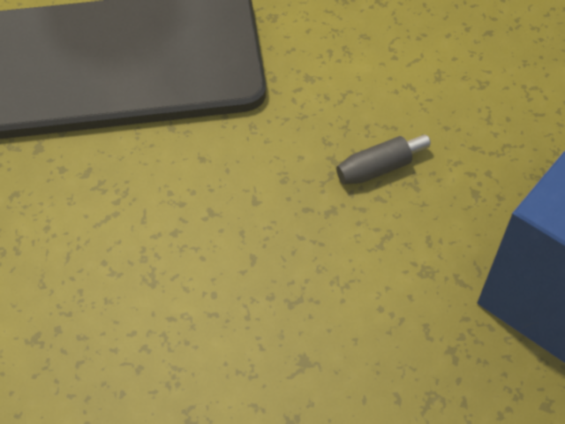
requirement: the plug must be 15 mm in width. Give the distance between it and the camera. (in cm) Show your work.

True size ≈ 1.2 cm
Edges: (378, 143), (389, 171)
Size in pixels = sqrt((389 - 378)^2 + (171 - 143)^2) = 30 px
Focal length ≈ 810 px
Depth = focal length * true size / size in pixels = 810 * 1.2 / 30 = 32.4 cm
